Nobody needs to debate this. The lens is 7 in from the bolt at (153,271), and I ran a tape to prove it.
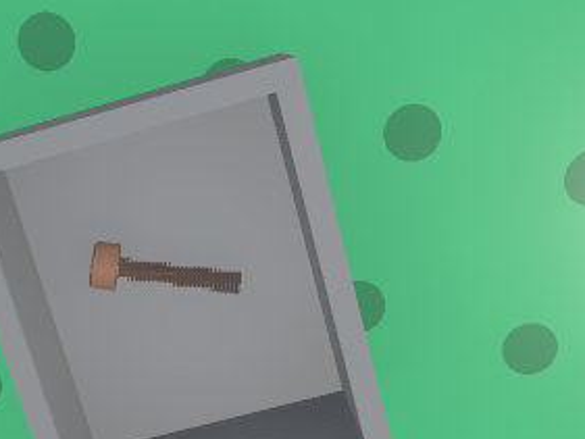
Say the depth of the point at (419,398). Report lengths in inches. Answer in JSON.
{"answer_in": 7.9}
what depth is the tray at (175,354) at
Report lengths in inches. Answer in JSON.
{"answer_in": 7.4}
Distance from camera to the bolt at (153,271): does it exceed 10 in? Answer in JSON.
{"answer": false}
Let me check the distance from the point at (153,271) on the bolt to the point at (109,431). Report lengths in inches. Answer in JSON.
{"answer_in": 1.6}
